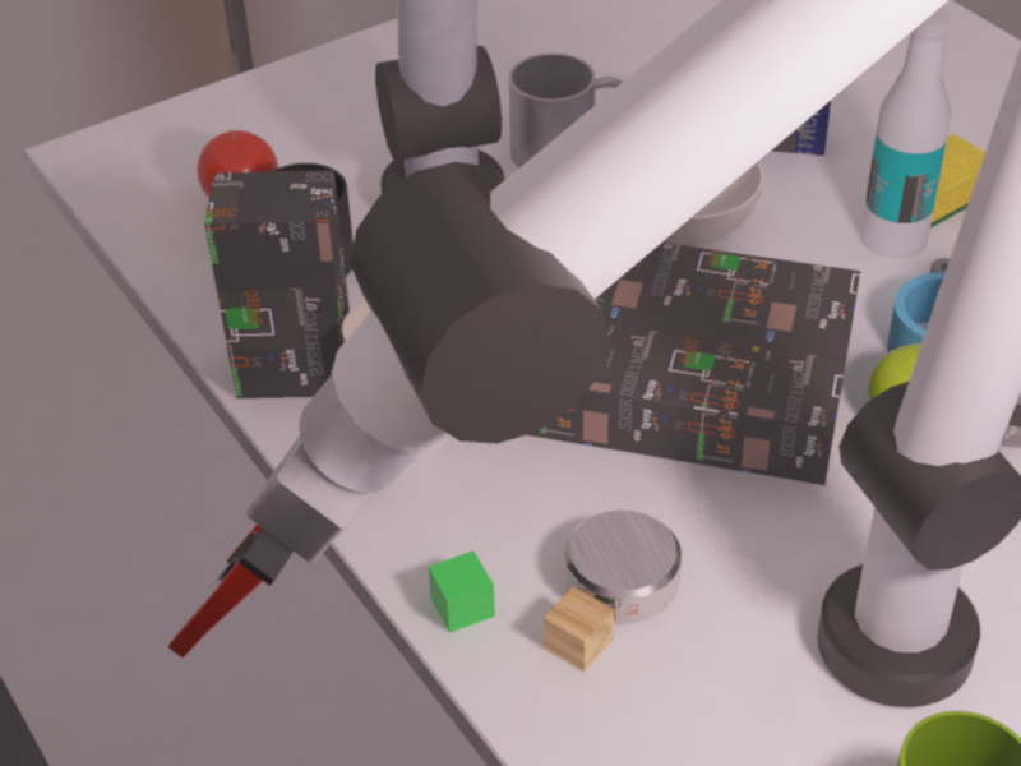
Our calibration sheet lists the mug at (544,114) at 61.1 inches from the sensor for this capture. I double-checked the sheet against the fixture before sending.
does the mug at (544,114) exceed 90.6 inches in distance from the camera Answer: No
